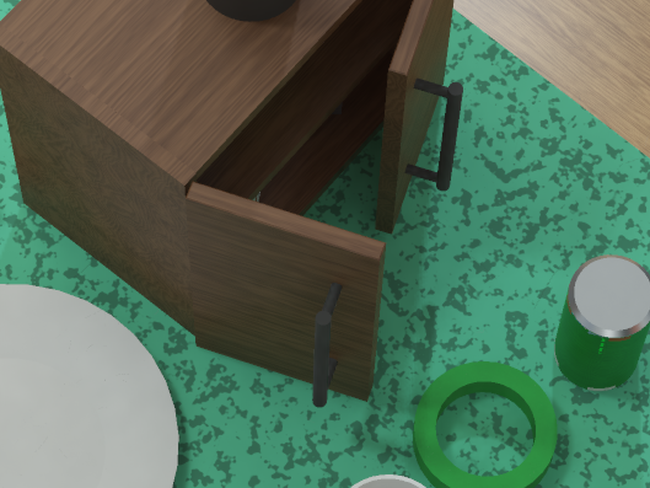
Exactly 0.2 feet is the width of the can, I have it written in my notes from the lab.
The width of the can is 0.2 feet.
